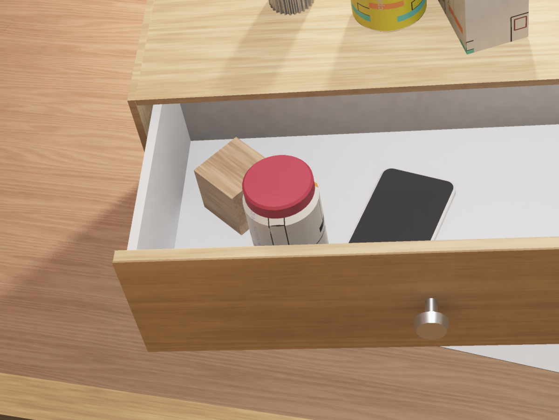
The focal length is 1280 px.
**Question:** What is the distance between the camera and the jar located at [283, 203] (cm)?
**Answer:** 103.3 cm

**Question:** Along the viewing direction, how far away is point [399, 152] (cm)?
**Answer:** 120.4 cm

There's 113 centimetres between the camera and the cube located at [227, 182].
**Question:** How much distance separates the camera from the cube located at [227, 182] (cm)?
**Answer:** 113 cm

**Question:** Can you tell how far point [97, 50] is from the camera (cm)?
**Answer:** 156.9 cm

